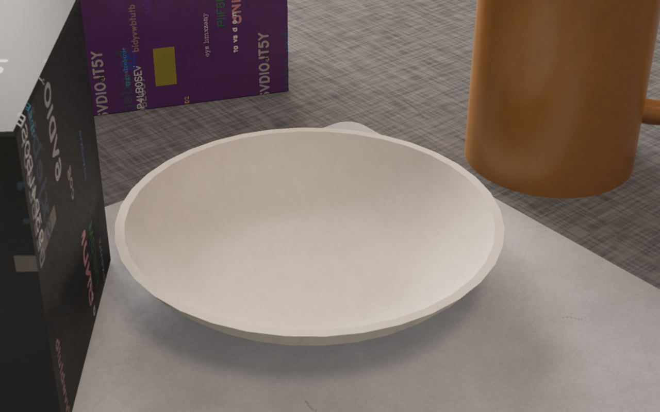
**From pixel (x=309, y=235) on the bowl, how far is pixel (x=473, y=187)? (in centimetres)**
5.8 cm

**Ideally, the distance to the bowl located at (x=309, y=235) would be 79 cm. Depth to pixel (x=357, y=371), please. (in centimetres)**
I'd say 31.9 cm.

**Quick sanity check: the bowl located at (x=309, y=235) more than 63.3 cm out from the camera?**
no

